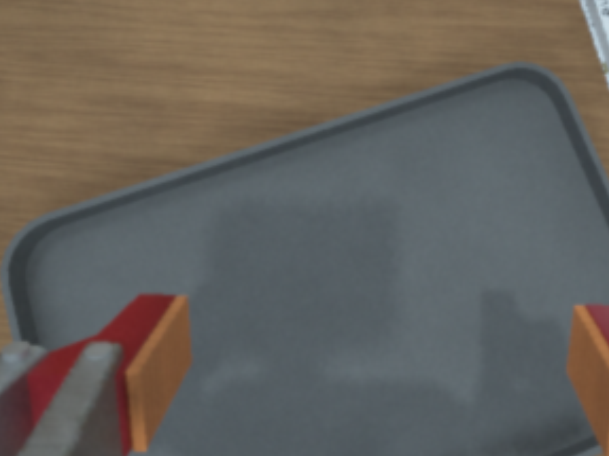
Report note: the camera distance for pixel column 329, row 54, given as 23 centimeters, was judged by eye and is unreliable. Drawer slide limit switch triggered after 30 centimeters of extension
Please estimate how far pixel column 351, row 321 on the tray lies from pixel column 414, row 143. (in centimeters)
About 8 centimeters.
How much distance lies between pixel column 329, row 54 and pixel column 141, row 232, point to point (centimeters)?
About 12 centimeters.
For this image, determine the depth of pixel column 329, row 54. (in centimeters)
About 30 centimeters.
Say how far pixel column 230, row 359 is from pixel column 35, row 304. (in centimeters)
About 8 centimeters.
